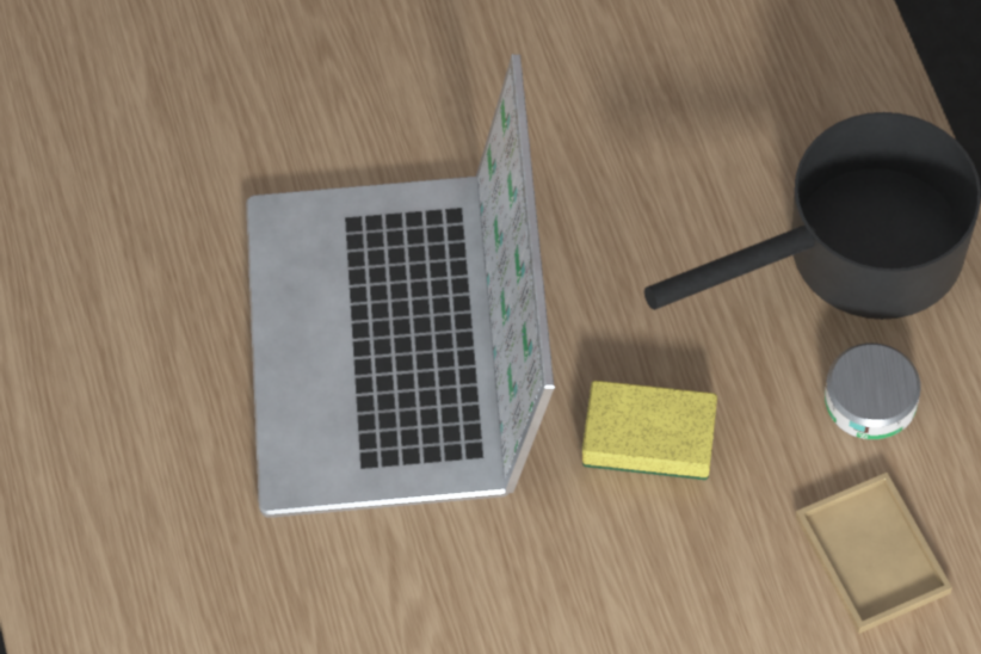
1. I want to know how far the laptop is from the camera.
8.1 feet
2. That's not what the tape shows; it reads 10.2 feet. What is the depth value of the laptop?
10.2 feet
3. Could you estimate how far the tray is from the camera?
9.8 feet
